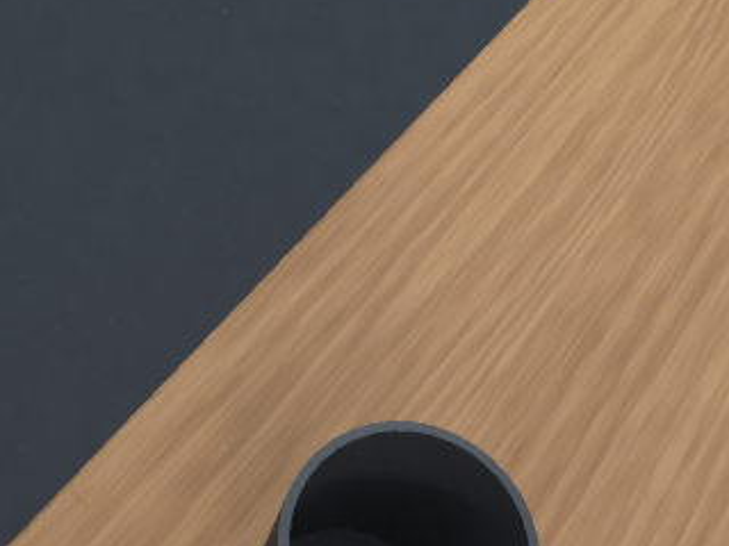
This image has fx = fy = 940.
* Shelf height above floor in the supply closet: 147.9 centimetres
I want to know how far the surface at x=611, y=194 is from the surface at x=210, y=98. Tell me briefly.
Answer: About 107 centimetres, straight-line.
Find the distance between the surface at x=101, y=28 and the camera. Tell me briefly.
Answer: 148.2 centimetres from the camera.
